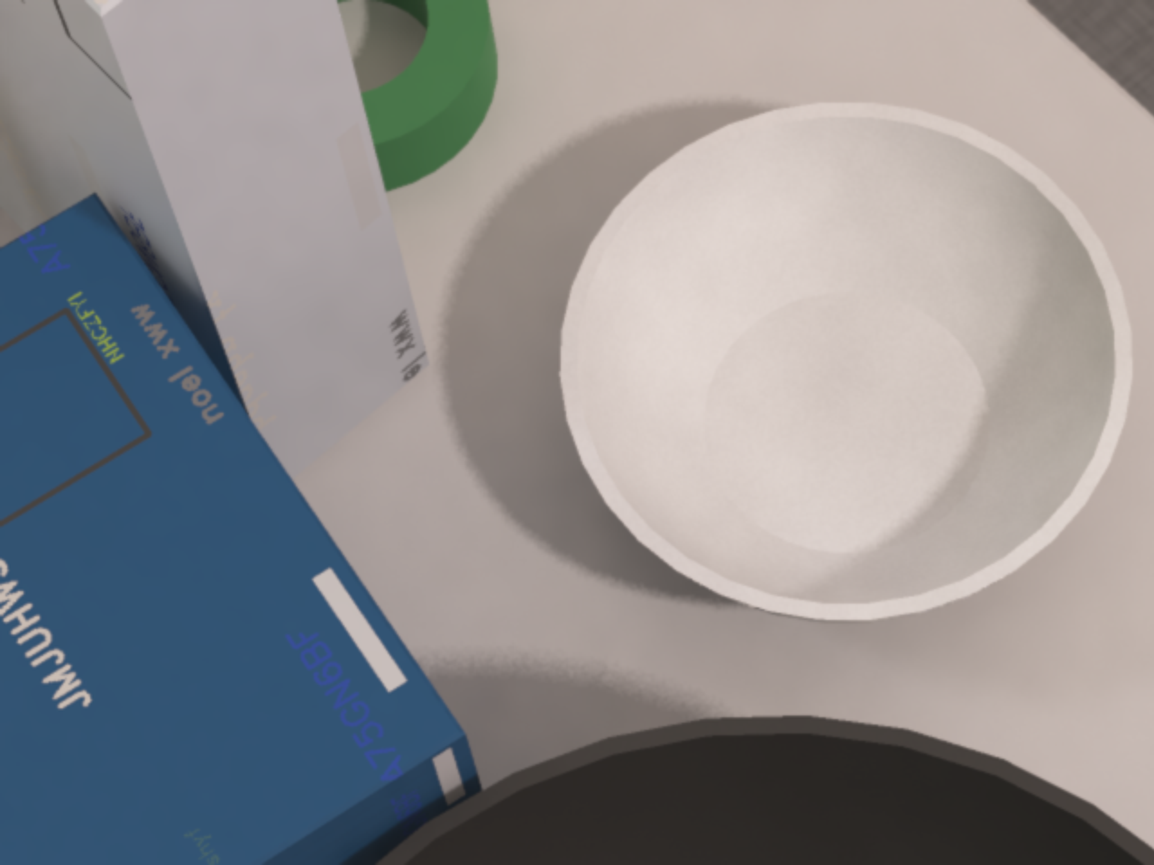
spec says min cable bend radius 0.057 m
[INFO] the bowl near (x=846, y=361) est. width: 0.101 m
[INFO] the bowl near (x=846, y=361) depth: 0.686 m
